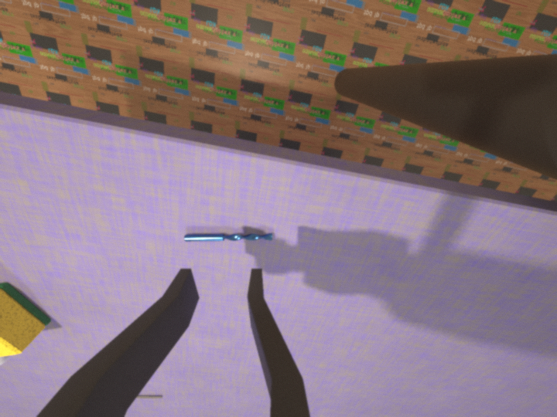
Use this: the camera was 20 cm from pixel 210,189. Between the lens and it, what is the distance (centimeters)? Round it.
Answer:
It's 20 cm away.
